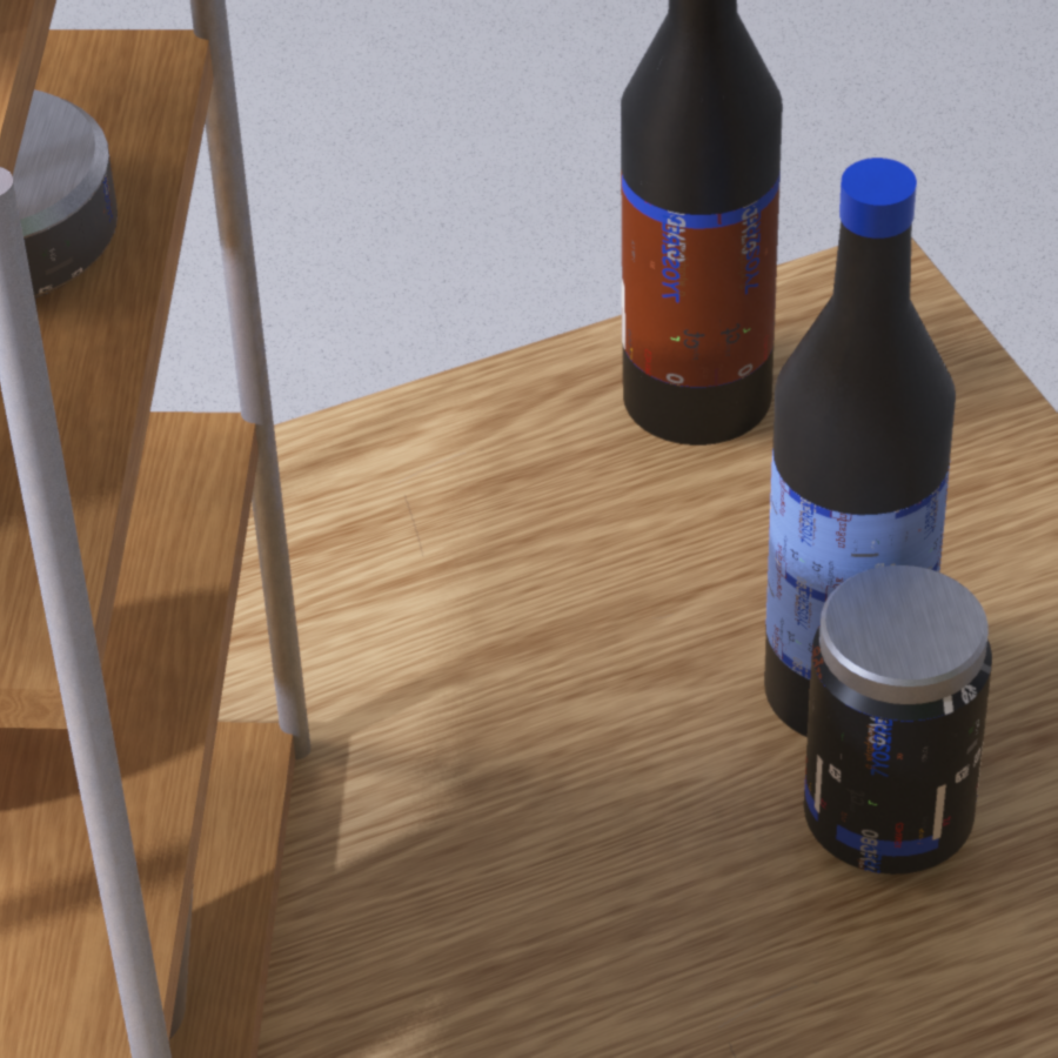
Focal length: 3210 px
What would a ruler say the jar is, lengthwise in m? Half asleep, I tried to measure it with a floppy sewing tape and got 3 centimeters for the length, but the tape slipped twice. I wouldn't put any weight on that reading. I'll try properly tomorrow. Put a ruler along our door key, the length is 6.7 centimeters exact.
0.14 meters.
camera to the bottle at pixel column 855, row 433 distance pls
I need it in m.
1.33 meters.
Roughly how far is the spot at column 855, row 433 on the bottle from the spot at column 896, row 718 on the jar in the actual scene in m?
0.12 meters.
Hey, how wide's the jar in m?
0.07 meters.
